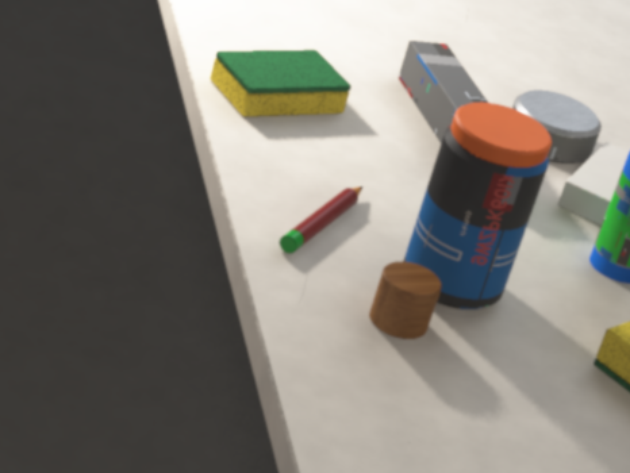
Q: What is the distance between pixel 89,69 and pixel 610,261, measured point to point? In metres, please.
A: It comes to 2.03 meters.
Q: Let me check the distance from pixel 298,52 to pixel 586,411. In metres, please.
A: I'd say 0.5 meters.
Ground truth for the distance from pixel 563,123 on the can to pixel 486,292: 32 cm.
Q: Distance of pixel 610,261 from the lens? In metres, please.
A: That's 1.68 meters.
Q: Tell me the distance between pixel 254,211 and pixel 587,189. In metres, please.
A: It comes to 0.32 meters.
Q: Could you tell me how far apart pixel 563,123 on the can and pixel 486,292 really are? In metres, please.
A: 0.32 meters, as you mentioned.
